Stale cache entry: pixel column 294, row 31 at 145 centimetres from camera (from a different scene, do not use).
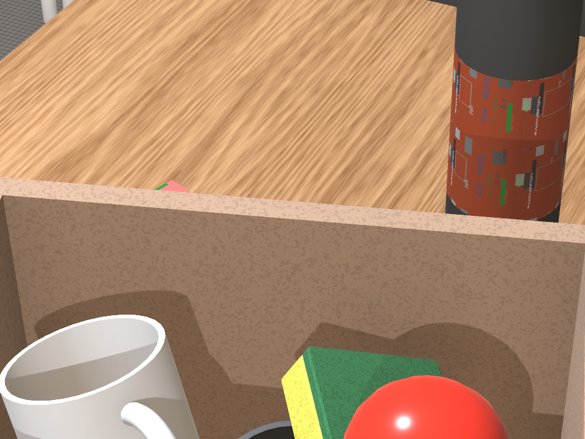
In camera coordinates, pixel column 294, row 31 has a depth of 127.5 centimetres.
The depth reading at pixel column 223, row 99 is 119.7 centimetres.
